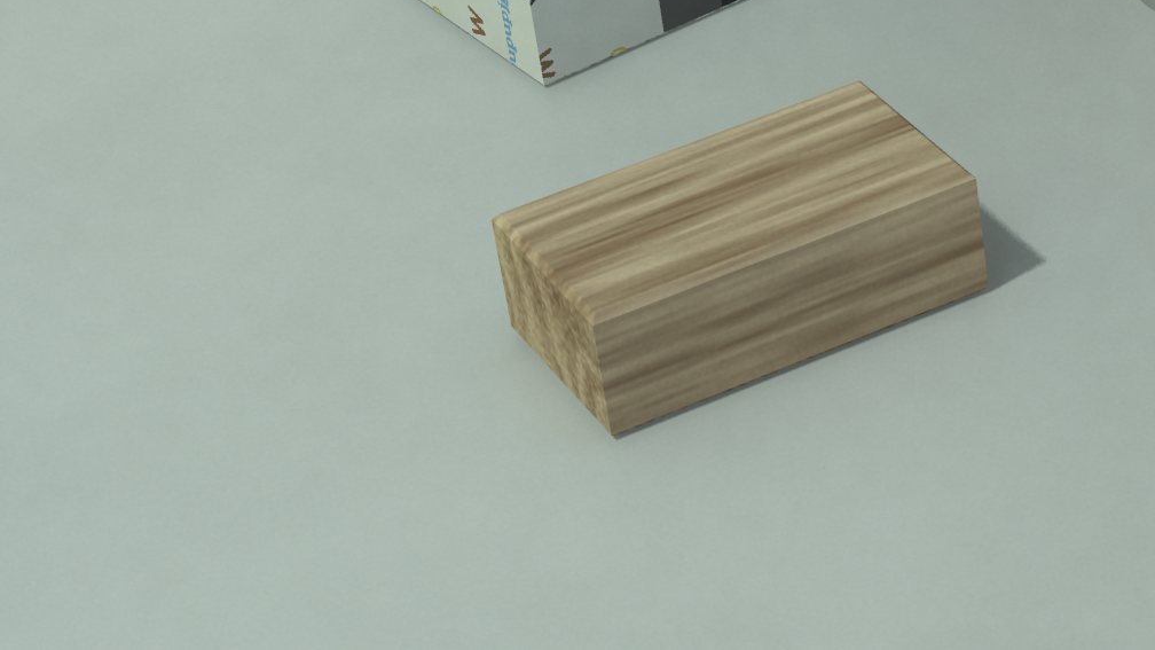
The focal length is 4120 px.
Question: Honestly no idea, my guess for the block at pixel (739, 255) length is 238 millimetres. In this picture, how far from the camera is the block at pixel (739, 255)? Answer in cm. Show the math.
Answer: Actual size ≈ 7.1 cm
Edges: (523, 337), (967, 172)
Size in the image = sqrt((967 - 523)^2 + (337 - 172)^2) = 474 px
Depth = focal length * actual size / size in the image = 4120 * 7.1 / 474 = 61.7 cm
